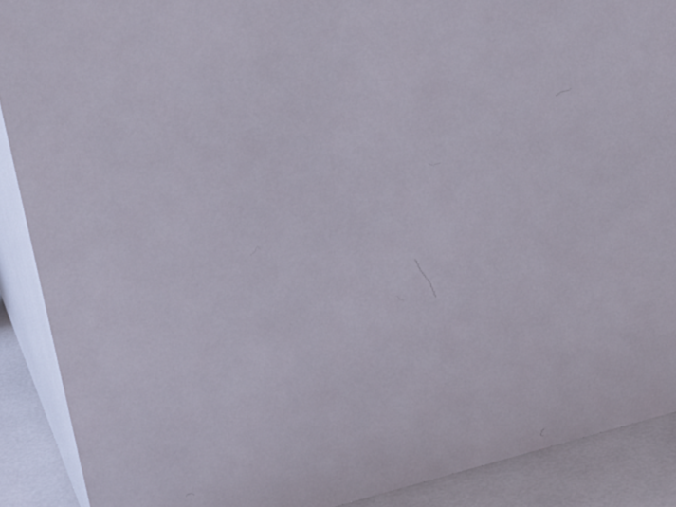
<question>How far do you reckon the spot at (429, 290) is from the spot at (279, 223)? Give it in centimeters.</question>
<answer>Roughly 3.1 centimeters.</answer>
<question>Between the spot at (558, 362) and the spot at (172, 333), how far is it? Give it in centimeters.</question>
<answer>Roughly 7.3 centimeters.</answer>
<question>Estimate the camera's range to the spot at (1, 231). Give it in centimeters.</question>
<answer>Roughly 41.6 centimeters.</answer>
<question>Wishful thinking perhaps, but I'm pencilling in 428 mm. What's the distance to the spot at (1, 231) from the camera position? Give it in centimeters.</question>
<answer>Roughly 41.6 centimeters.</answer>
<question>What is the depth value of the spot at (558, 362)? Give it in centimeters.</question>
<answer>Roughly 37 centimeters.</answer>
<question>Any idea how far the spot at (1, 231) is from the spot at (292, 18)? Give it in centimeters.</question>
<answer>Roughly 10.8 centimeters.</answer>
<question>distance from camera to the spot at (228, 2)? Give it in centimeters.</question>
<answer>Roughly 33 centimeters.</answer>
